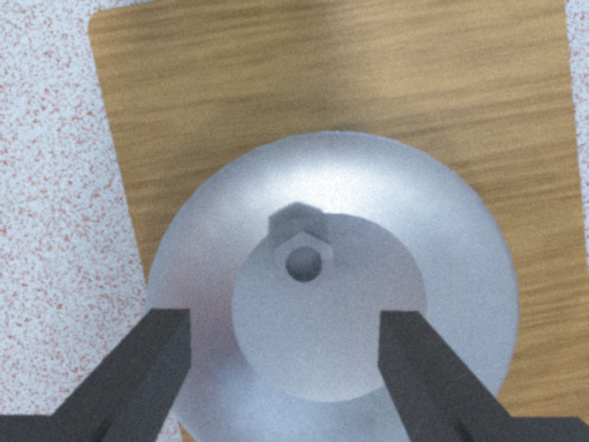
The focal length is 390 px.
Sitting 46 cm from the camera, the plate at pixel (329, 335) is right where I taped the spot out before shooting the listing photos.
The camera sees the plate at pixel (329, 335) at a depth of 46 cm.
